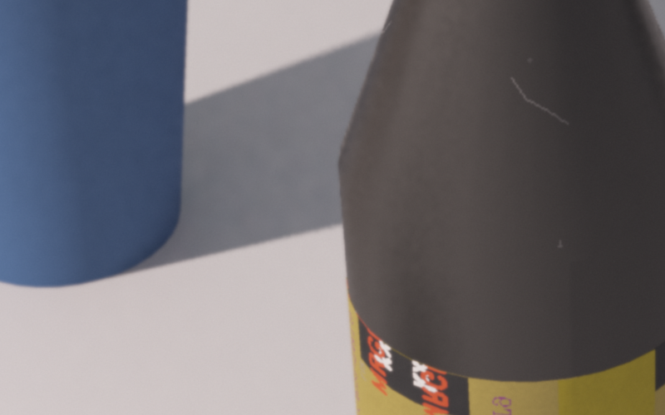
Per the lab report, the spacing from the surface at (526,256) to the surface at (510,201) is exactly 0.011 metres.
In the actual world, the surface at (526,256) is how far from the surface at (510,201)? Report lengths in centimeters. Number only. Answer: 1.1
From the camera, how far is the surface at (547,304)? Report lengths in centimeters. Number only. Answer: 52
